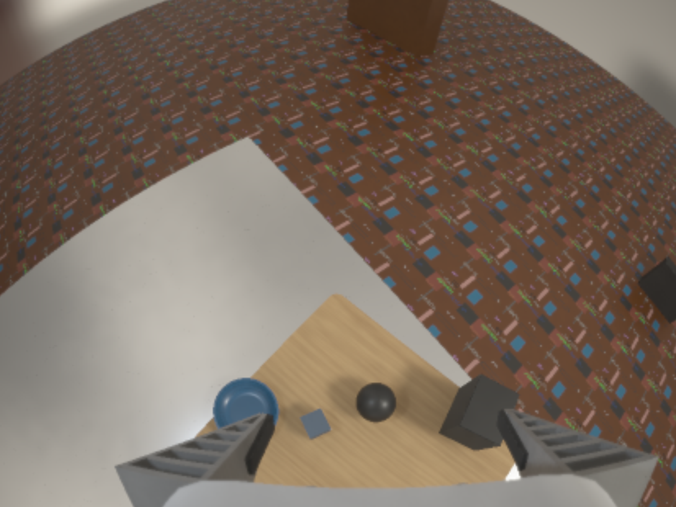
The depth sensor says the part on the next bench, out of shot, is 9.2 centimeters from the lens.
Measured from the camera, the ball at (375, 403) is 38.8 centimeters away.
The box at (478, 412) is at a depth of 35.5 centimeters.
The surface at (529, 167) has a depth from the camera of 176.6 centimeters.
